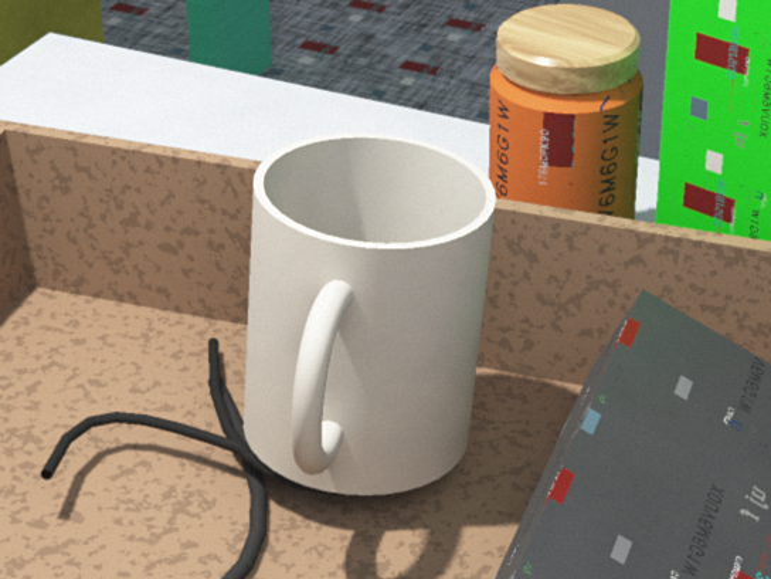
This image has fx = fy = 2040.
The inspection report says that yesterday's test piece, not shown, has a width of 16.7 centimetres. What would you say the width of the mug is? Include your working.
Distance from the camera ≈ 69.0 cm
Endpoints: (249, 301), (481, 327)
Size in the image = √((481 − 249)² + (327 − 301)²) = 233 px
True size = distance from the camera × size in the image ÷ focal length = 69.0 × 233 ÷ 2040 = 7.9 cm
